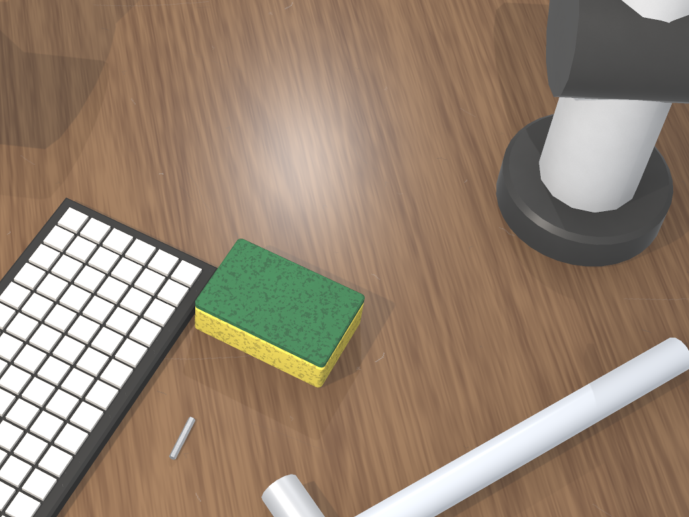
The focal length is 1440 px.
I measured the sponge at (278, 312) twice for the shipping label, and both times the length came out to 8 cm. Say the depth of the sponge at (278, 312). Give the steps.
Actual size = 8.0 cm, as given
Edges: (211, 278), (346, 344)
Size in pixels = sqrt((346 - 211)^2 + (344 - 278)^2) = 150 px
Distance = focal length * actual size / size in pixels = 1440 * 8.0 / 150 = 76.8 cm
